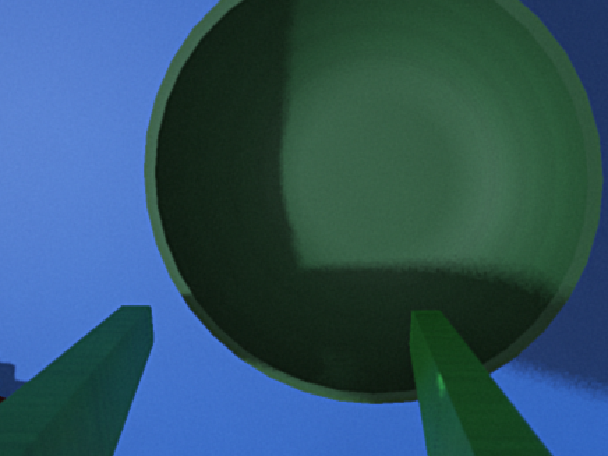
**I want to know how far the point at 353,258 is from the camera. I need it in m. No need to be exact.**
0.18 metres.

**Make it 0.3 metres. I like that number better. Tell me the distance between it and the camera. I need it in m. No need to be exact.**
0.18 metres.

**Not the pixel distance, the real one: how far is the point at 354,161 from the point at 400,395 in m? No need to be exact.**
0.06 metres.

